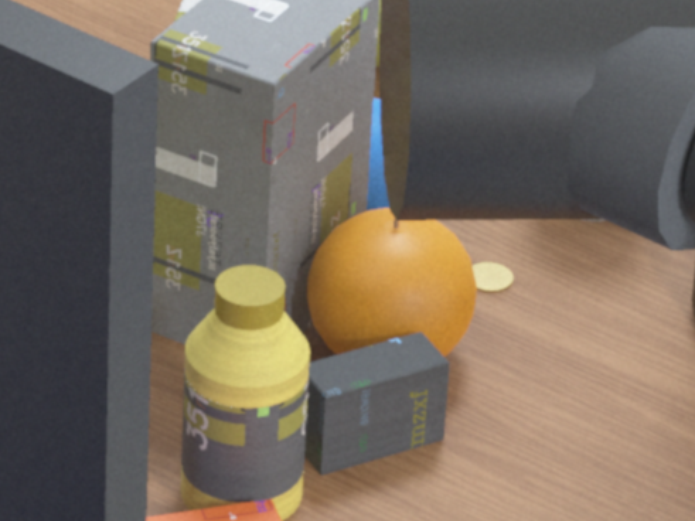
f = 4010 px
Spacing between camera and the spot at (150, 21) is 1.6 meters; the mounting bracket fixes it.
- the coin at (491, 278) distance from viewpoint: 1.5 meters.
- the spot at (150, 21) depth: 1.6 meters.
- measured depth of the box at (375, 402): 1.4 meters.
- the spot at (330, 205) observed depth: 1.4 meters.
